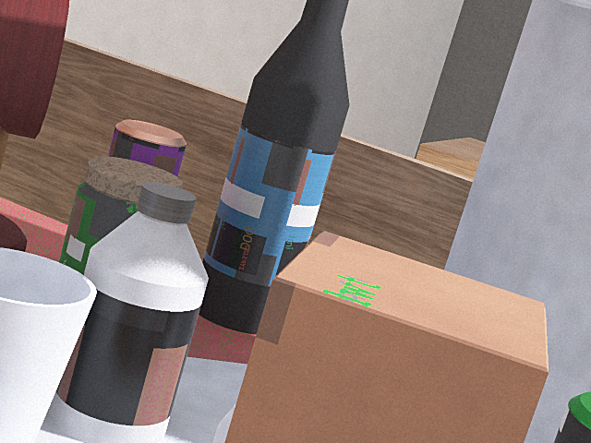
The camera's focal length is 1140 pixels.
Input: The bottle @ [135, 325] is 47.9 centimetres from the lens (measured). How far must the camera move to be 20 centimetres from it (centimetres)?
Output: 27.9
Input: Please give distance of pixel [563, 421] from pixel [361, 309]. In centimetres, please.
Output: 22.1
